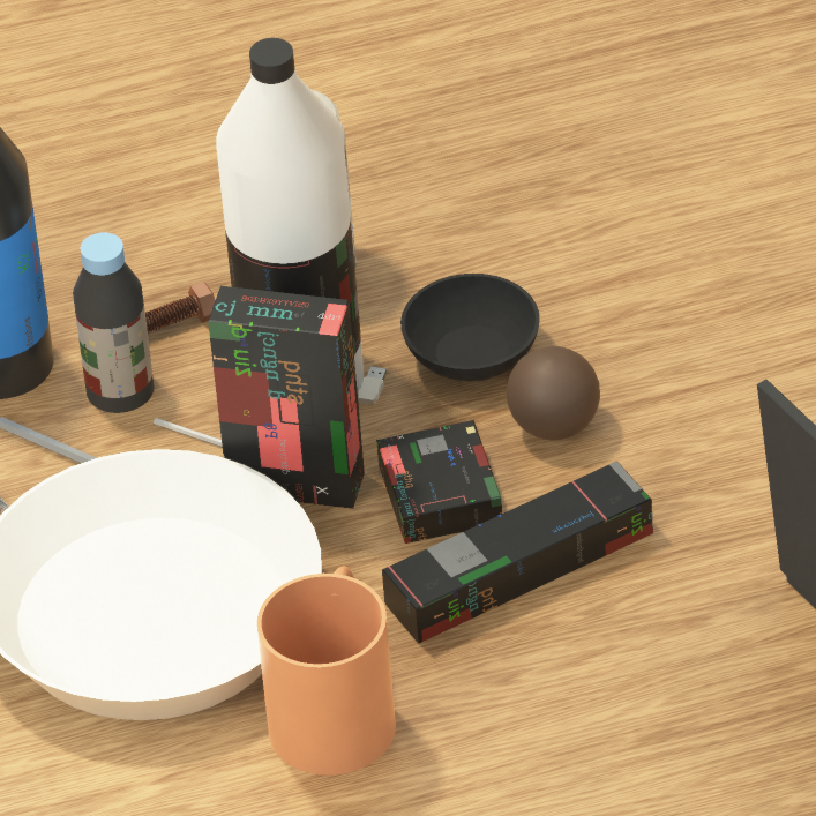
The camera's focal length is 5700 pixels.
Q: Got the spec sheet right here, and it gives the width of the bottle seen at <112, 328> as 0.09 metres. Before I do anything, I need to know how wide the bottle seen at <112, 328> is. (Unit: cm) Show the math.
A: Real span = 9.0 cm (your figure)
There's nothing to calculate: the width is 9.0 cm.
